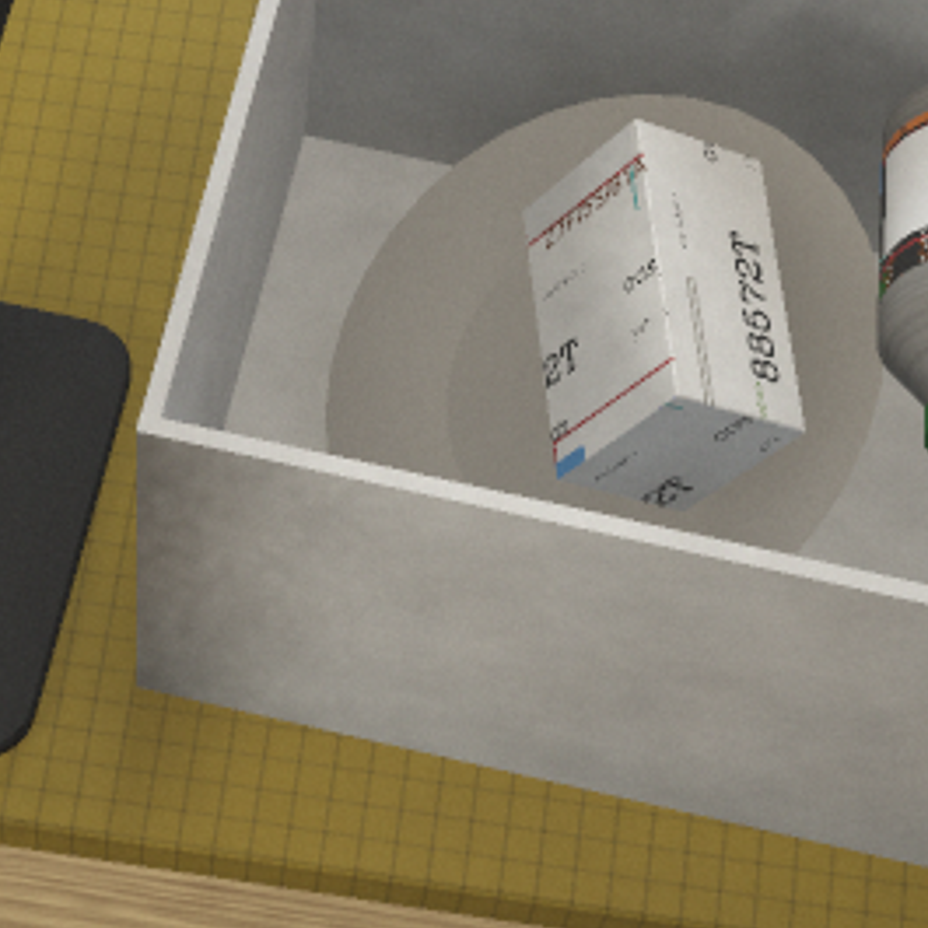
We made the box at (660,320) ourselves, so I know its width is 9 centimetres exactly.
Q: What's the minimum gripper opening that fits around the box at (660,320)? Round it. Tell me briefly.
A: The width of the box at (660,320) is 9 centimetres.
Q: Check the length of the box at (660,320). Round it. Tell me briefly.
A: The overall length of the box at (660,320) works out to 14 centimetres.
